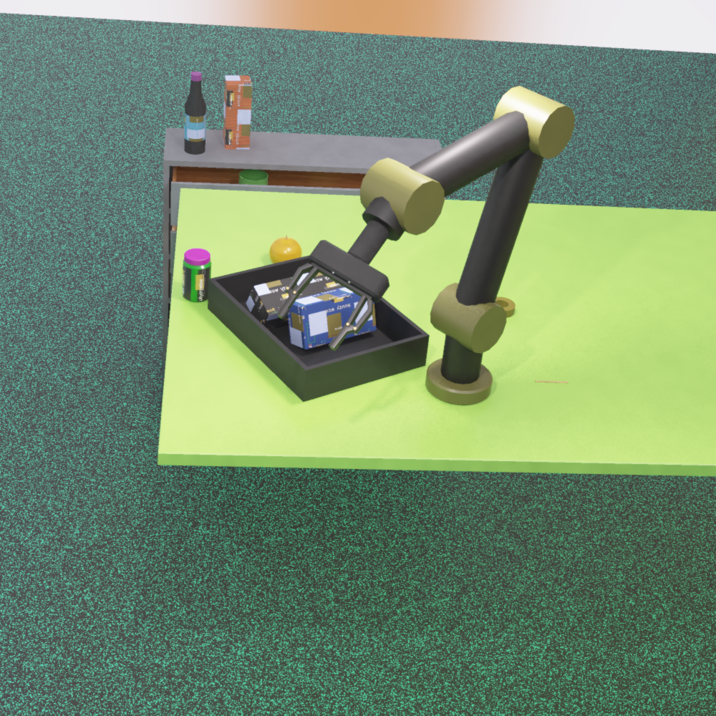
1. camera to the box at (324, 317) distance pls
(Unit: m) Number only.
2.75
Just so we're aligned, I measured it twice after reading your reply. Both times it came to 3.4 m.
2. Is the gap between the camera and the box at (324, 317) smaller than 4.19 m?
yep
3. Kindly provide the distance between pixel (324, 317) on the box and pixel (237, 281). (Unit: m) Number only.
0.31
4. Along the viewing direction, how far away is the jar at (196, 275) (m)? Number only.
3.54
